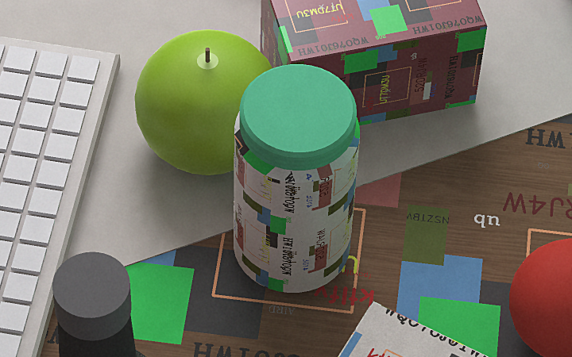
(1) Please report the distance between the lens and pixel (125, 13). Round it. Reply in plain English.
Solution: Measured from the camera, pixel (125, 13) is 129cm away.
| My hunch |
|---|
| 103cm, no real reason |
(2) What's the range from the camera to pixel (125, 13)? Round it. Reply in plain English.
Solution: The distance between the lens and pixel (125, 13) is 129cm.
